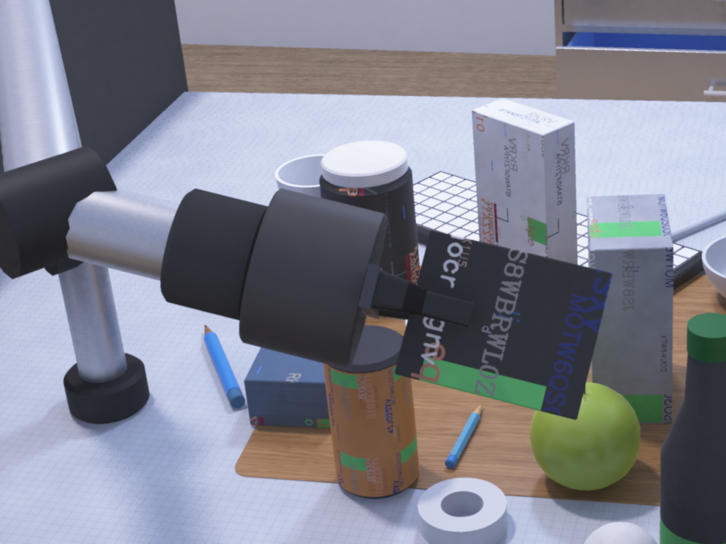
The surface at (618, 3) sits 289 cm from the camera.
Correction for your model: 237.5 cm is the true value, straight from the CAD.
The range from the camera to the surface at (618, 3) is 237.5 cm.
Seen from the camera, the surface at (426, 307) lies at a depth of 58.6 cm.
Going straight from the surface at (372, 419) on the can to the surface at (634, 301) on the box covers 18.6 cm.
